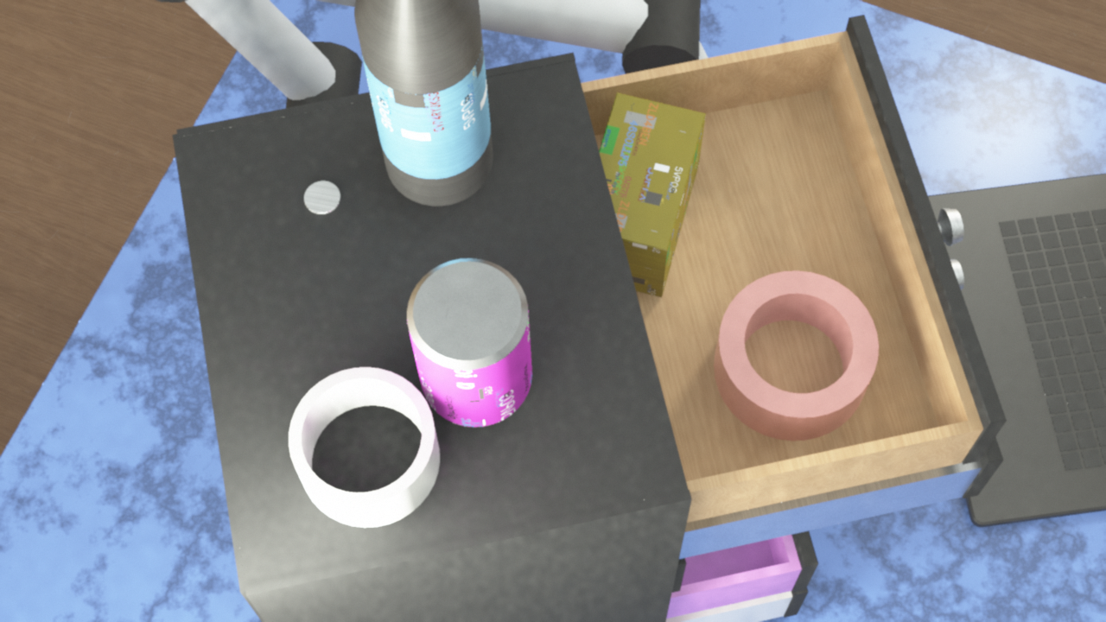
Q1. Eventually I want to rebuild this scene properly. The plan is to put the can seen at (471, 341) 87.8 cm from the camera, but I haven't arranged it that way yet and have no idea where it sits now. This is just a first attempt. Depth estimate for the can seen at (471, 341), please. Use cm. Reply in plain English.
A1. The camera is separated from the can seen at (471, 341) by 101.7 cm.

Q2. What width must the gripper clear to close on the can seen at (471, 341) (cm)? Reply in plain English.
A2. The can seen at (471, 341) has a width of 7.1 cm.

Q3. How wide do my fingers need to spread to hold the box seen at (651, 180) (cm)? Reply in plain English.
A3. The box seen at (651, 180) has a width of 5.7 cm.

